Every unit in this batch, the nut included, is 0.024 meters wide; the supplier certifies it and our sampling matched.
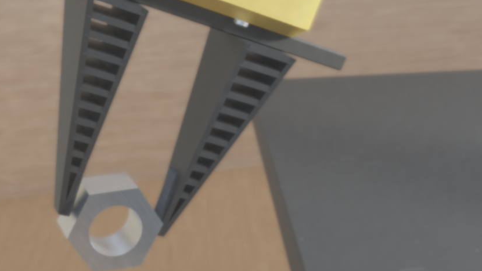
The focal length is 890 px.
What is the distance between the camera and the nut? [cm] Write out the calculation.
Actual size ≈ 2.4 cm, as given
Endpoints: (75, 249), (144, 196)
Size in the image = sqrt((144 - 75)^2 + (249 - 196)^2) = 87 px
Depth = focal length * actual size / size in the image = 890 * 2.4 / 87 = 24.6 cm
